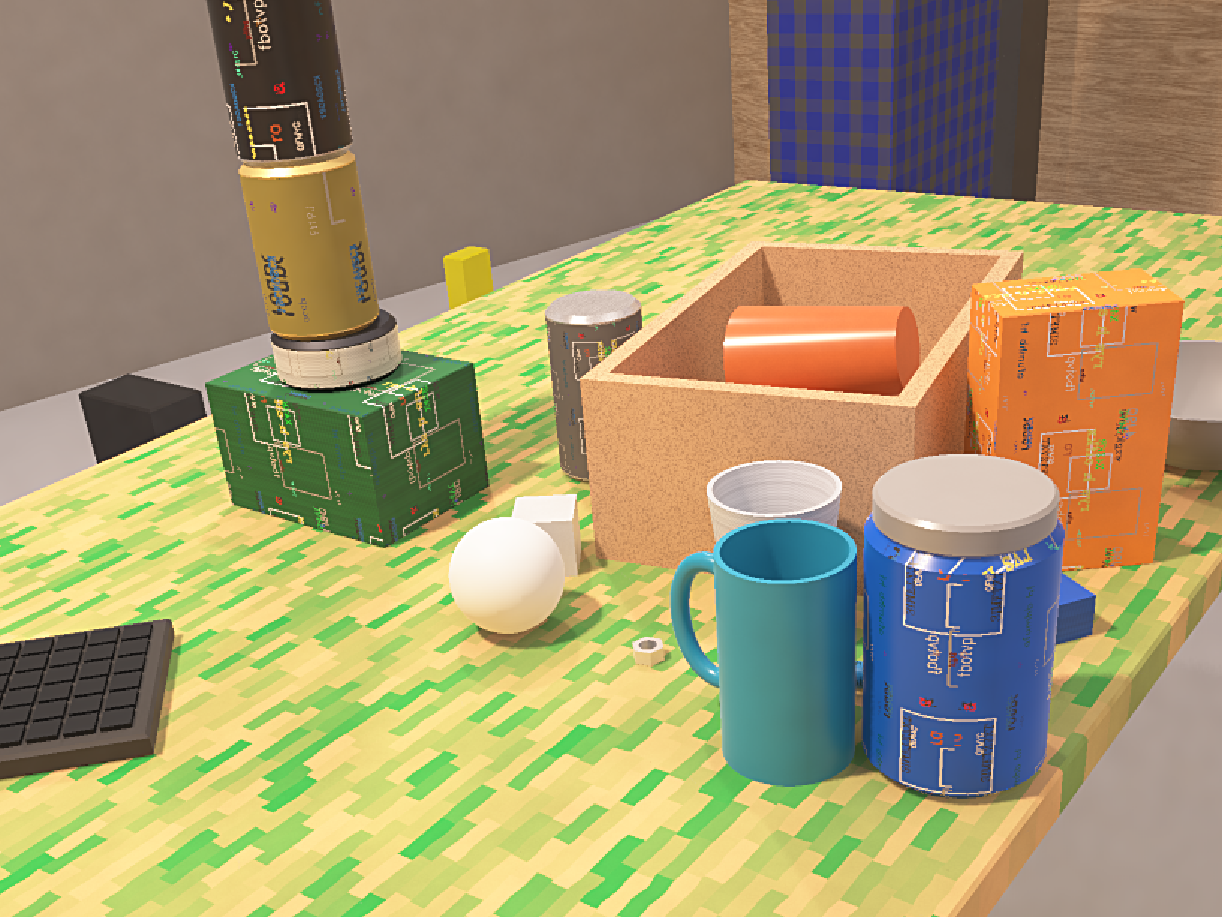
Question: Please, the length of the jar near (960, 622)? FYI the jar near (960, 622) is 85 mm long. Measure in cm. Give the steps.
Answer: Real span = 8.5 cm (given)
So the length is 8.5 cm.
